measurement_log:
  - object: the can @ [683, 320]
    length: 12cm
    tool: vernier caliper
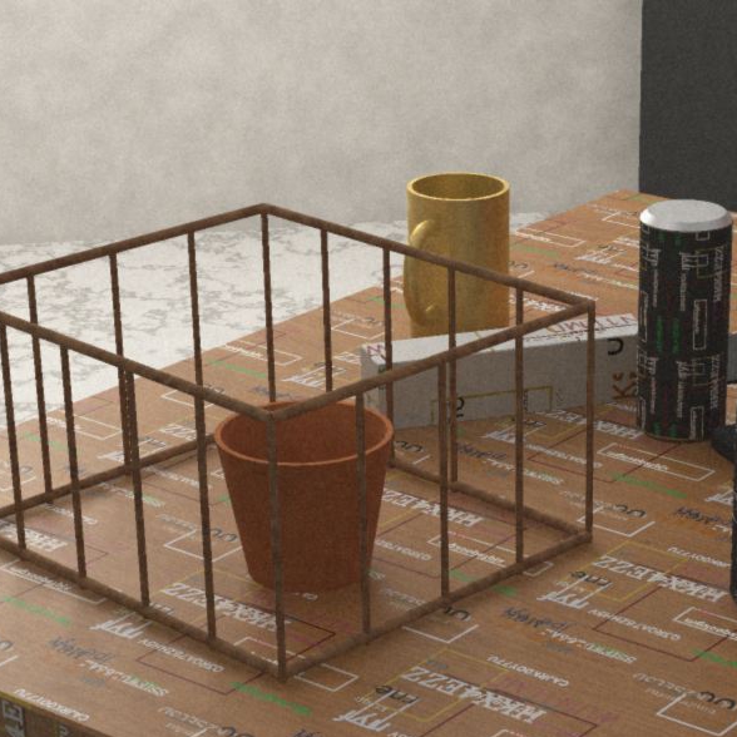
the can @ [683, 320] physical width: 4.4cm
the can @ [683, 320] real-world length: 12cm
